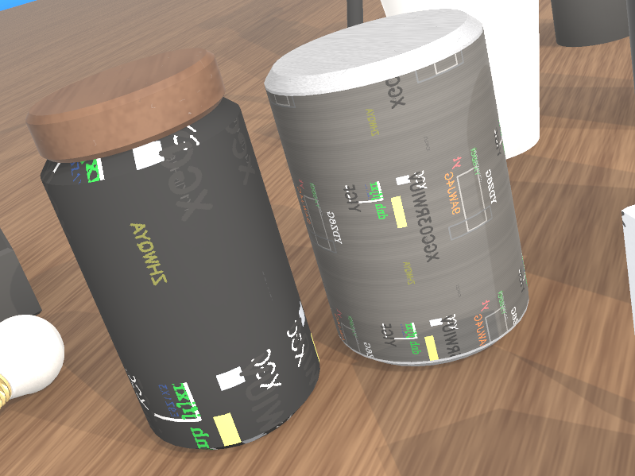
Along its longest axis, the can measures 12.4 centimeters.
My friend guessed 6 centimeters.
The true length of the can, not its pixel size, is 12.4 centimeters.
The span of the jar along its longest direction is 13.2 centimeters.
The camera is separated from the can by 23 centimeters.
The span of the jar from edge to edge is 6.3 centimeters.
